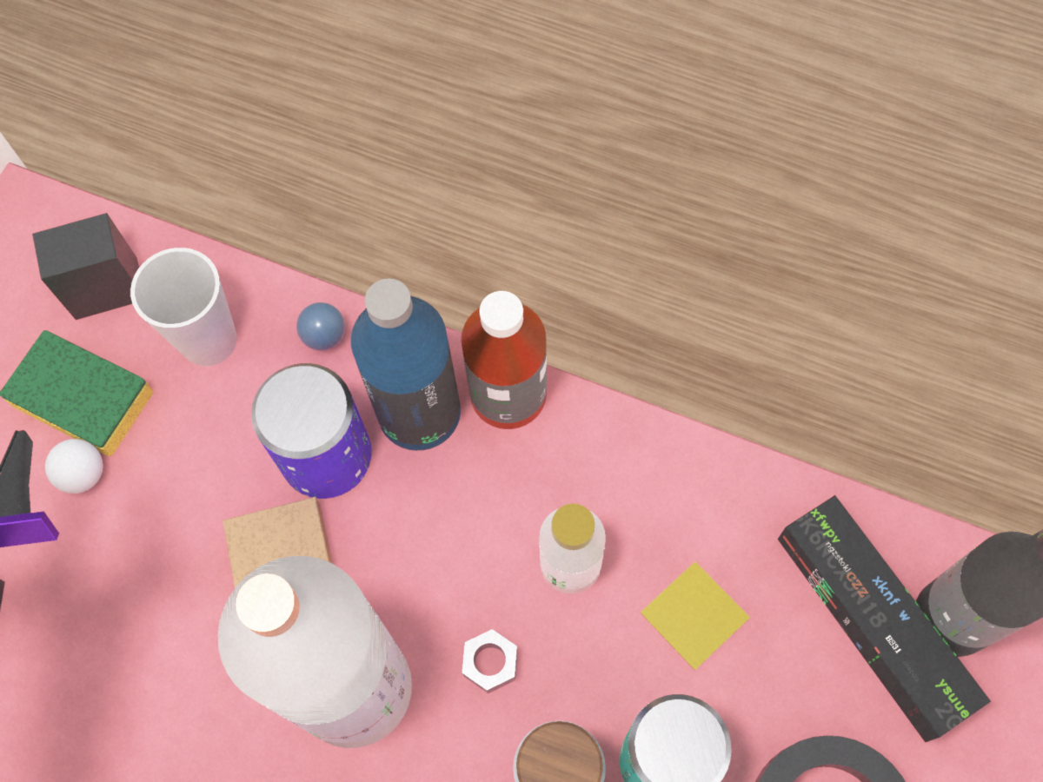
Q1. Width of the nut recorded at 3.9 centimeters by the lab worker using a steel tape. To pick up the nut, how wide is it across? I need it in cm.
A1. The stated value is 3.9 centimeters.

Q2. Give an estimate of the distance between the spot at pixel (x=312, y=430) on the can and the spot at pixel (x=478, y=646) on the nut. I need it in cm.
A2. I get 20.5 centimeters.

